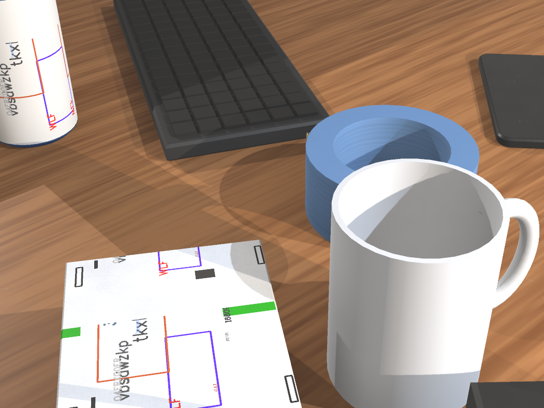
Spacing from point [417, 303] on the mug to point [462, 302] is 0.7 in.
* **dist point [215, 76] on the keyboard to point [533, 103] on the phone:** 8.8 in
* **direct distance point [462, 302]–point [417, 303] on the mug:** 0.7 in
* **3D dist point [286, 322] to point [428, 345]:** 3.7 in
